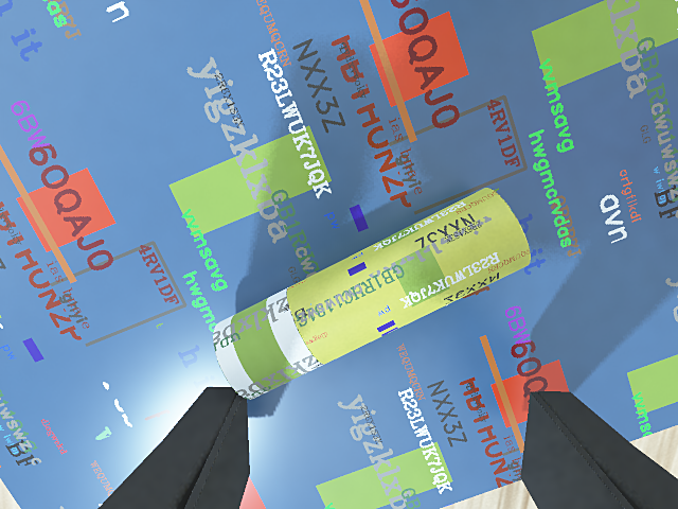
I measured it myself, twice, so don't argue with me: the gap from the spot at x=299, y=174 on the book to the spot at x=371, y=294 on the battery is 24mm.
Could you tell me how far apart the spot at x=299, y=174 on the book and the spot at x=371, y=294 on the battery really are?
24mm
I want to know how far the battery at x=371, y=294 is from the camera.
61mm
